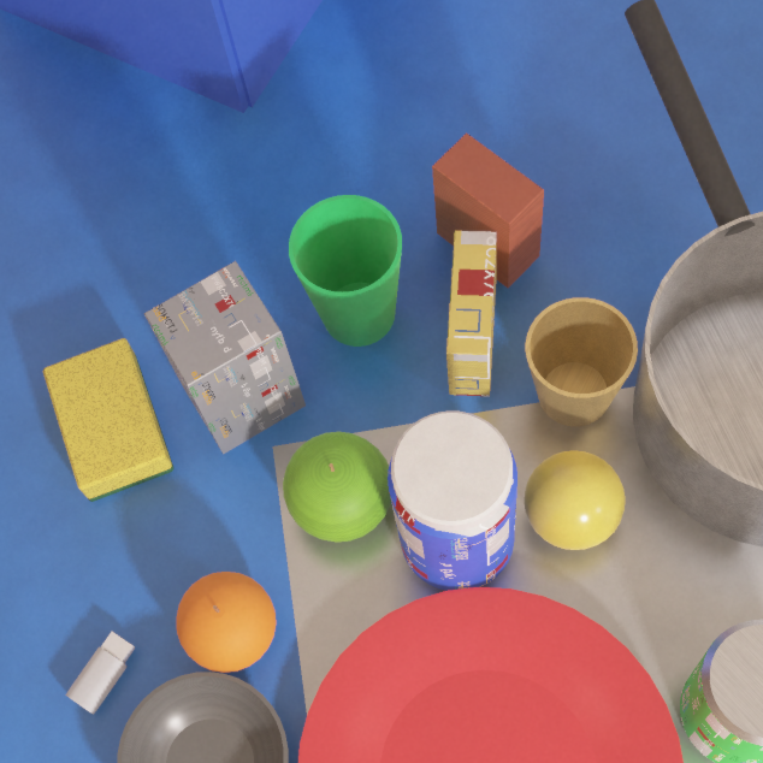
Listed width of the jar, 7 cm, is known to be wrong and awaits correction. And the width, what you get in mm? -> 74 millimeters.
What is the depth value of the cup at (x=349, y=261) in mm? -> 1025 millimeters.
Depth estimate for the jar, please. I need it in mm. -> 821 millimeters.
